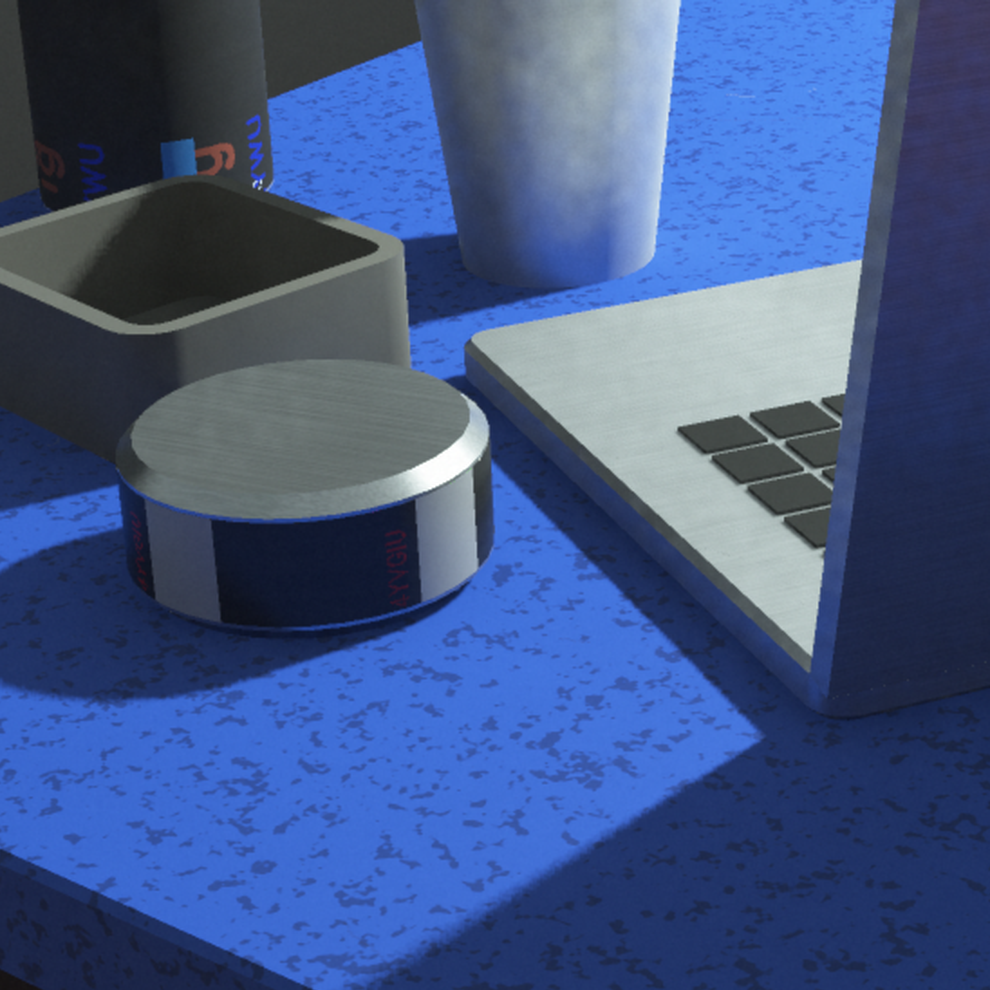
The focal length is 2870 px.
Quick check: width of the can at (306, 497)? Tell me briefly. I'd say 8.3 cm.
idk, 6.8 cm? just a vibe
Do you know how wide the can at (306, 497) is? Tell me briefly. Around 8.3 cm, I'd say.
